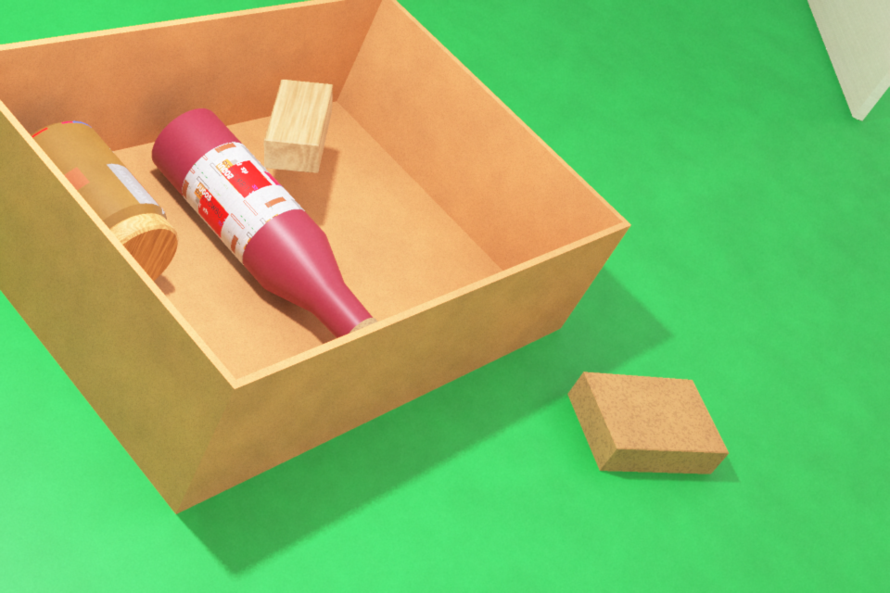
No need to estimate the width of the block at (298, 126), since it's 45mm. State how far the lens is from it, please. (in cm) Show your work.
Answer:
Actual size = 4.5 cm (from the question)
Edges: (269, 119), (326, 132)
Size in the image = sqrt((326 - 269)^2 + (132 - 119)^2) = 58 px
Focal length: about 1300 px
Depth = focal length * actual size / size in the image = 1300 * 4.5 / 58 = 100.9 cm
